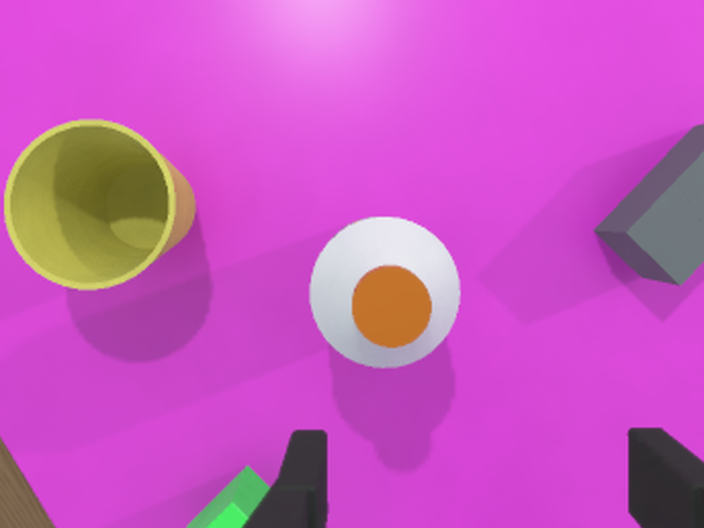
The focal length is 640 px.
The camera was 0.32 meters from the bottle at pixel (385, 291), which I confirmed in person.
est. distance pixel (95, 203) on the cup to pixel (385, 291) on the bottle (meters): 0.3
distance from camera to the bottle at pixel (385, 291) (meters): 0.32
